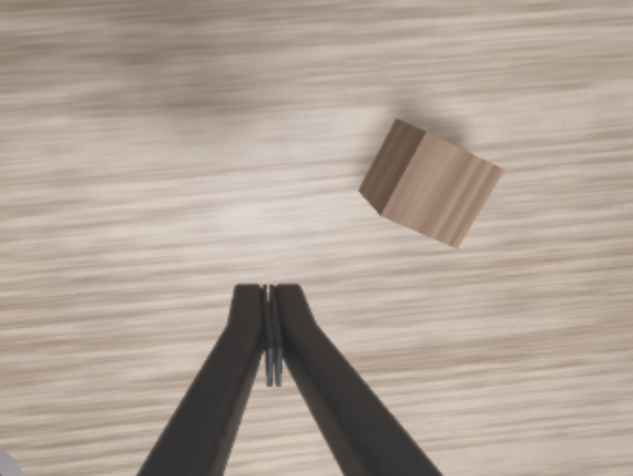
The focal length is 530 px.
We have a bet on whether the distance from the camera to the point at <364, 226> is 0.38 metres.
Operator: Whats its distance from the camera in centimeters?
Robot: 29.4 cm
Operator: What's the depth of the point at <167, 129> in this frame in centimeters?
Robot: 25.6 cm
